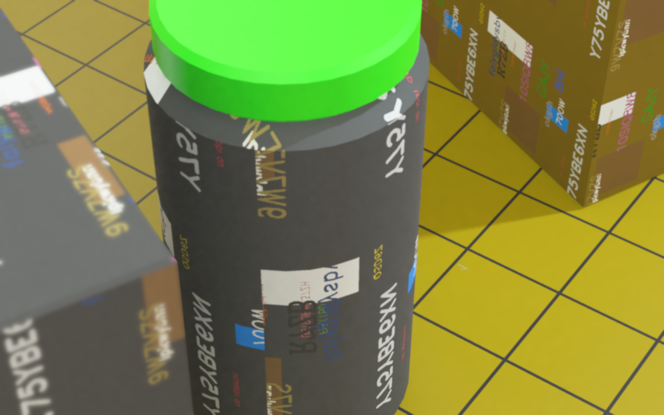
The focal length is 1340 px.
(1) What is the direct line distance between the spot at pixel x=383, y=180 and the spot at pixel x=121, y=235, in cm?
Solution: 16.3 cm
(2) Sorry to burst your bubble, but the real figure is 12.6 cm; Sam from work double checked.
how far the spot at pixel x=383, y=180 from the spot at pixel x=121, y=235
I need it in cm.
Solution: 12.6 cm
